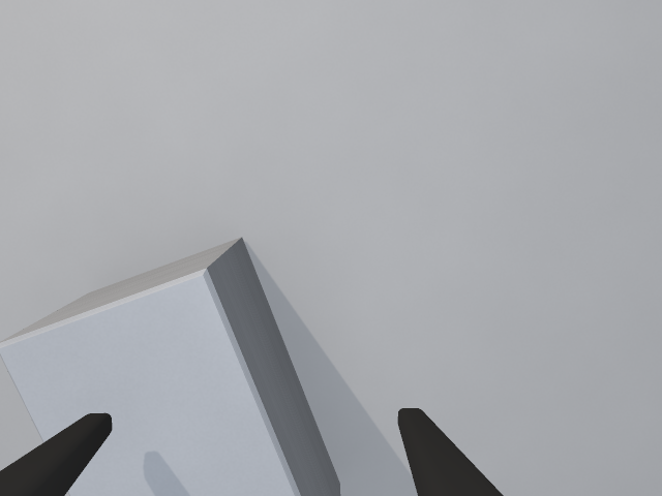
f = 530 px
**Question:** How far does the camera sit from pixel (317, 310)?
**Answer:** 0.188 m

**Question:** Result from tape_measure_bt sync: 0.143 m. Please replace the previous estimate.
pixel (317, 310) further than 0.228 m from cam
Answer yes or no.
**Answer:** No

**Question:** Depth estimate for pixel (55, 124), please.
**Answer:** 0.135 m

